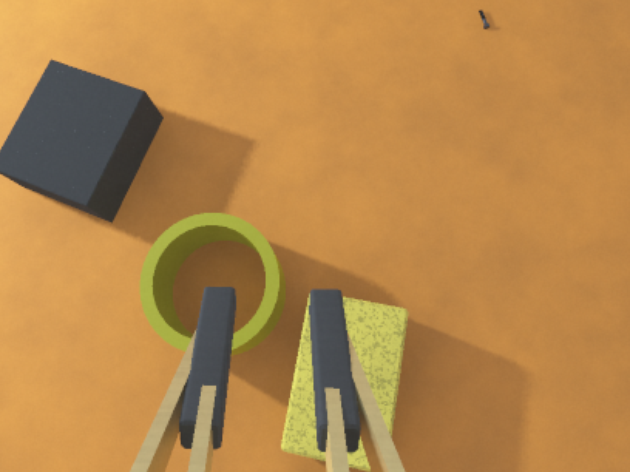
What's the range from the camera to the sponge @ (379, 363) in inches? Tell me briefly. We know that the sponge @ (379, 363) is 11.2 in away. 11.2 in.
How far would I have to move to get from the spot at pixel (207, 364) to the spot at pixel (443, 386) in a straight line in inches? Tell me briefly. It comes to 9.9 in.
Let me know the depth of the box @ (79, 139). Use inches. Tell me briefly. 12.3 in from the camera.
